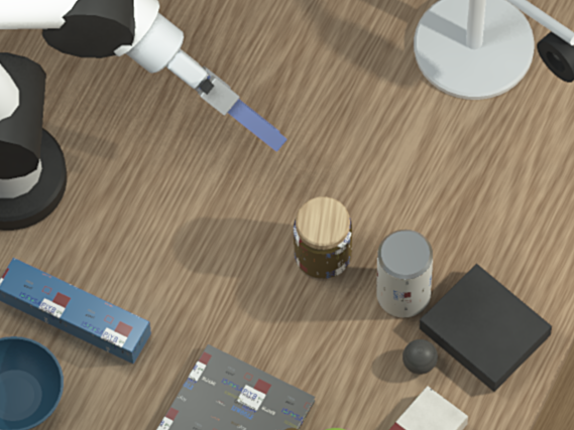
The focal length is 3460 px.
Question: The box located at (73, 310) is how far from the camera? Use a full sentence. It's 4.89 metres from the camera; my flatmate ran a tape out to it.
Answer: The range from the camera to the box located at (73, 310) is 4.89 metres.

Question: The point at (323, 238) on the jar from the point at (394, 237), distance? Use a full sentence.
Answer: The vector from the point at (323, 238) on the jar to the point at (394, 237) has a length of 0.1 metres.

